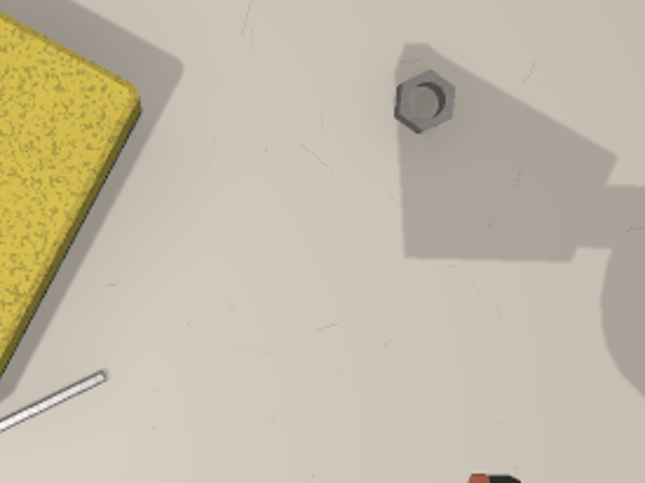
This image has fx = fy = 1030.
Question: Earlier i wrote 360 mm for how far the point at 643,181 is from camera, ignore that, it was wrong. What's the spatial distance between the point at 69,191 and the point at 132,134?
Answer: Between the point at 69,191 and the point at 132,134, the distance is 42 mm.

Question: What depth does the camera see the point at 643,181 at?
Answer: The camera sees the point at 643,181 at a depth of 342 mm.

